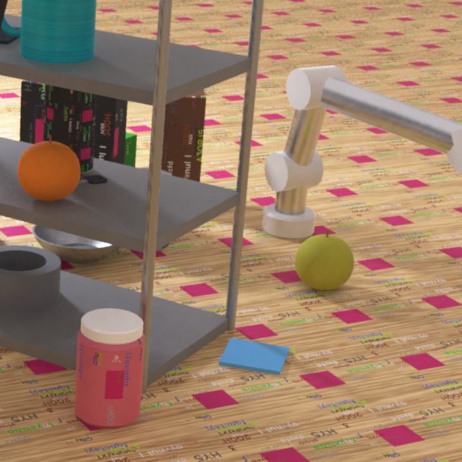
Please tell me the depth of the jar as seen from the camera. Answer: It's roughly 1.55 m from the lens.
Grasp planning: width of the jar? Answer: Close to 0.07 m.
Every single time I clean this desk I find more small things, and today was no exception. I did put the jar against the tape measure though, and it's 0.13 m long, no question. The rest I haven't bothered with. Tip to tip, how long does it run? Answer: 0.13 m end to end.
